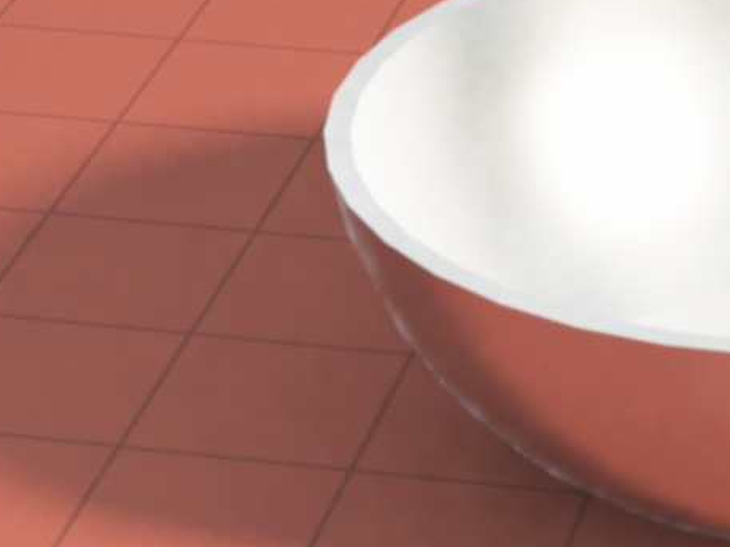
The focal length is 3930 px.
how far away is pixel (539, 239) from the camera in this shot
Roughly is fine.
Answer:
around 18 inches
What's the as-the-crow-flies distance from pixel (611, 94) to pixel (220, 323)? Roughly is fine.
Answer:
around 2 inches
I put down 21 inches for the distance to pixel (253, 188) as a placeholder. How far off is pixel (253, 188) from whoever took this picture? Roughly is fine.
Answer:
around 20 inches
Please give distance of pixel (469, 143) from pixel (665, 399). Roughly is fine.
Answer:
around 3 inches
